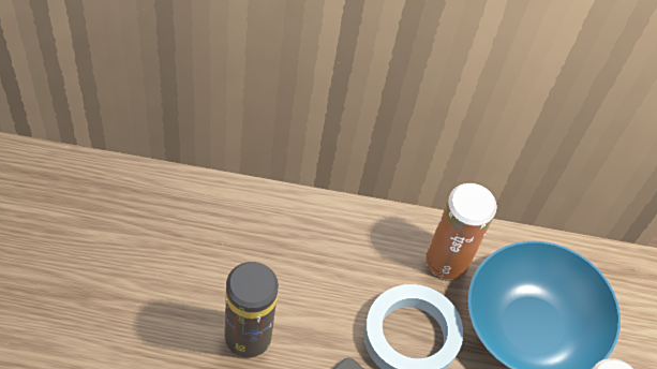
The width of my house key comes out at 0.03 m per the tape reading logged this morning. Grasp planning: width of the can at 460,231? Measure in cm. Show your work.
Distance ~ 108.5 cm
Edge pixels: (440, 222), (480, 241)
Size in pixels = sqrt((480 - 440)**2 + (241 - 222)**2) = 44 px
Focal length ~ 980 px
Real size = distance * size in pixels / focal length = 108.5 * 44 / 980 = 4.9 cm
